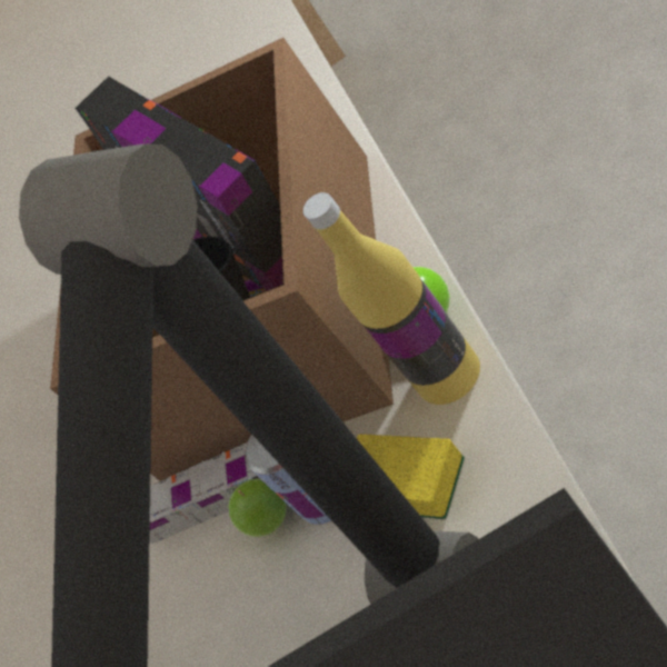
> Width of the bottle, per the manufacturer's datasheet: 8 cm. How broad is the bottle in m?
0.08 m
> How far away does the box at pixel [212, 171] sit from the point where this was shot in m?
1.54 m
